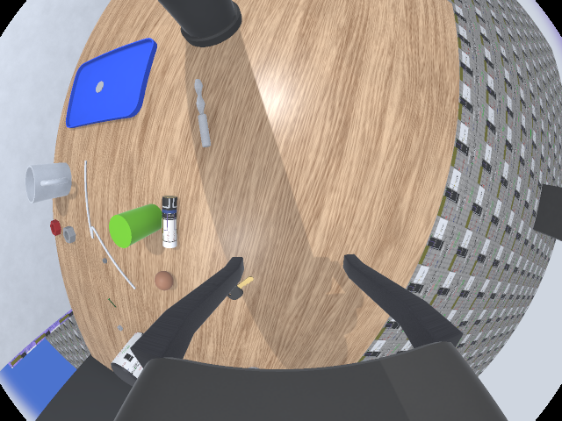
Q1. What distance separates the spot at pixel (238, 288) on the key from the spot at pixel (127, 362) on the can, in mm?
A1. Approximately 282 millimeters.

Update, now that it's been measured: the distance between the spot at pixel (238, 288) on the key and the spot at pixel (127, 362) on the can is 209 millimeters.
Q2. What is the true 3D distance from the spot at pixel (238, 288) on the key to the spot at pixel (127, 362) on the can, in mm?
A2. 209 millimeters.

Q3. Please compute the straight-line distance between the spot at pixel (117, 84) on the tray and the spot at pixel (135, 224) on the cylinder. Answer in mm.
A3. Approximately 183 millimeters.

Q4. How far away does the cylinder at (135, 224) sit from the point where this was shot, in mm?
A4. Approximately 148 millimeters.

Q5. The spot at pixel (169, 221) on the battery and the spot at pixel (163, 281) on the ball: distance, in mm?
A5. Approximately 69 millimeters.

